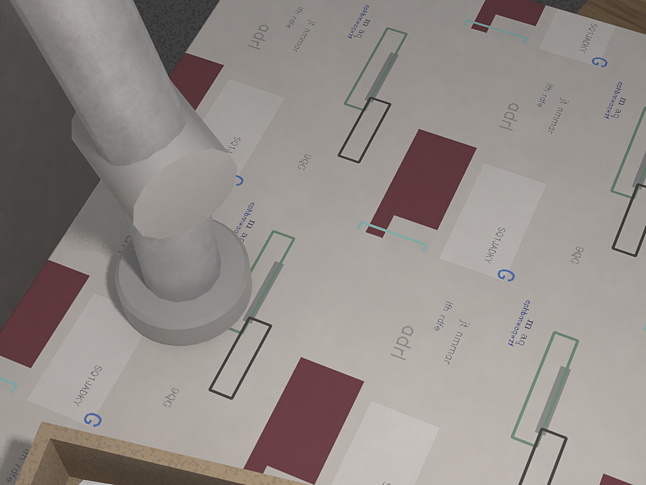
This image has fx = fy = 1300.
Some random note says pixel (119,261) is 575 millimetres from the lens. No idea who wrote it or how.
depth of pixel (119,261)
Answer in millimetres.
about 1107 millimetres

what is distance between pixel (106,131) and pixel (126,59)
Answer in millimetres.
about 71 millimetres

